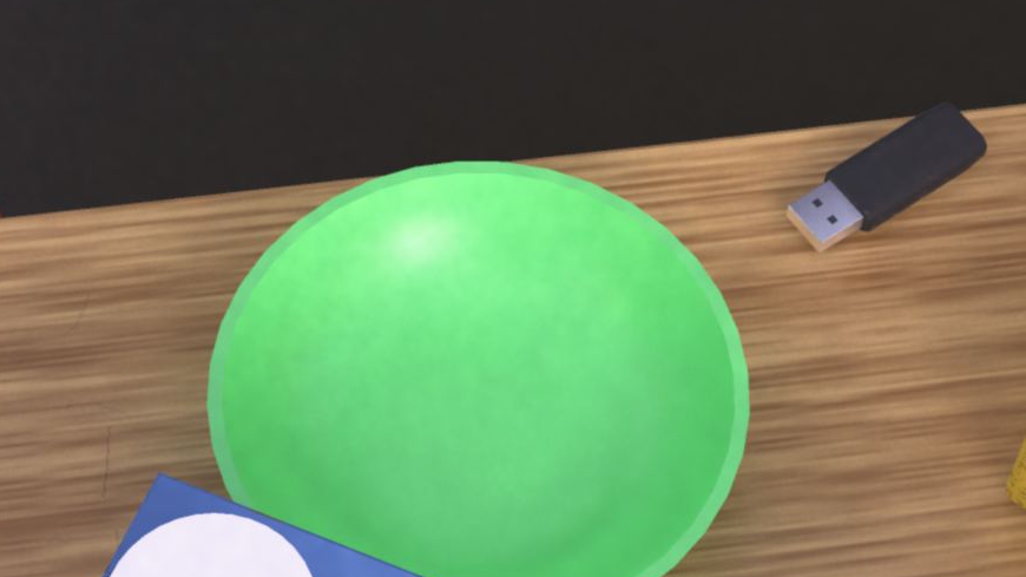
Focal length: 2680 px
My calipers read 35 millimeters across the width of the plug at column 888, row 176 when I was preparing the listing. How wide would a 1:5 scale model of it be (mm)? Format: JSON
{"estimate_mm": 7}
